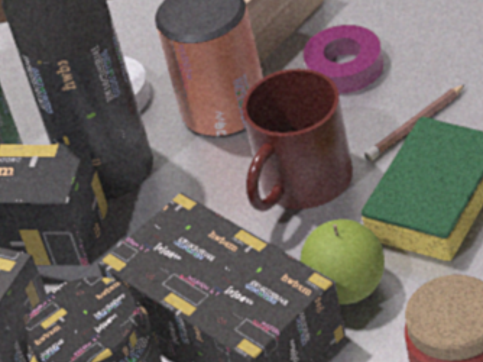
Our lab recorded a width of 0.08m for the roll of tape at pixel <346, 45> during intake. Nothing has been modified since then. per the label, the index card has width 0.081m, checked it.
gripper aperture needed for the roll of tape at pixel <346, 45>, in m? 0.08m
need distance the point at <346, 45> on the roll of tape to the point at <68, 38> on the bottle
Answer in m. 0.34m
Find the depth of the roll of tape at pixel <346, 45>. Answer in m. 1.78m
